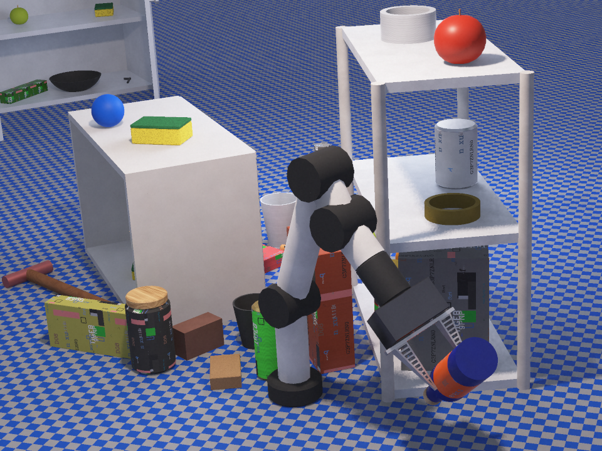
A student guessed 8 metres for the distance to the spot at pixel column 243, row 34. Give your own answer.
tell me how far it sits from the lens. 4.92 metres.
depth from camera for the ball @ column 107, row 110 2.38 metres.
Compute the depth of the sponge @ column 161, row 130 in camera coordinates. 2.27 metres.
